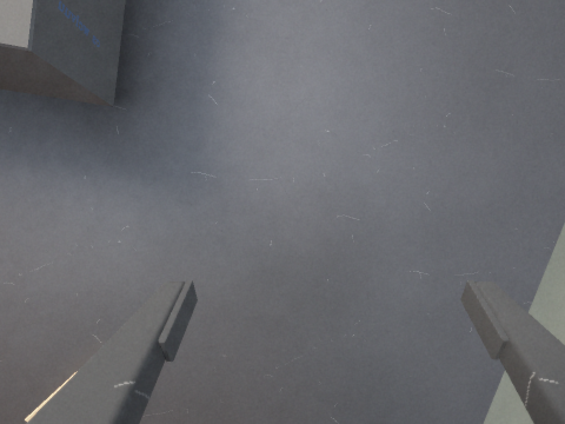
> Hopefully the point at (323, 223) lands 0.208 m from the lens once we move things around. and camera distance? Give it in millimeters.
about 207 millimeters
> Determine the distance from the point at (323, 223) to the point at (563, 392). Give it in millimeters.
about 152 millimeters
